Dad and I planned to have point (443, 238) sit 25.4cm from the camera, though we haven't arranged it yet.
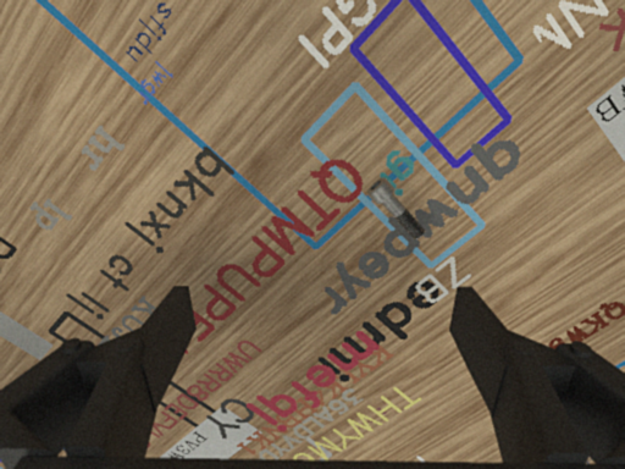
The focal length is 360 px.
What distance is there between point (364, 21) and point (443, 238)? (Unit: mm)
The distance is about 117 mm.

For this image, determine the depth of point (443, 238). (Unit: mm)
203 mm or so.

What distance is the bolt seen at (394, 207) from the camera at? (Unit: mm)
The bolt seen at (394, 207) sits about 186 mm away.

